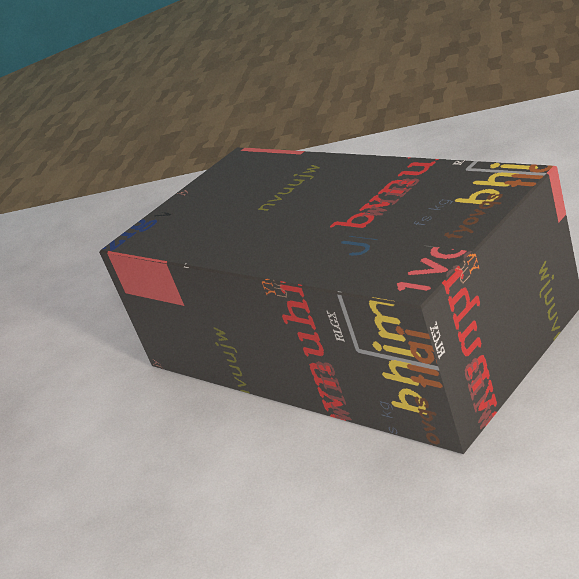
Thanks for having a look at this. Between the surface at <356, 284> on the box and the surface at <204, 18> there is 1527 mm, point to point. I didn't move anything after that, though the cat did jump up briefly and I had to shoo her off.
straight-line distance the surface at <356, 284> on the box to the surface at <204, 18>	1527 mm
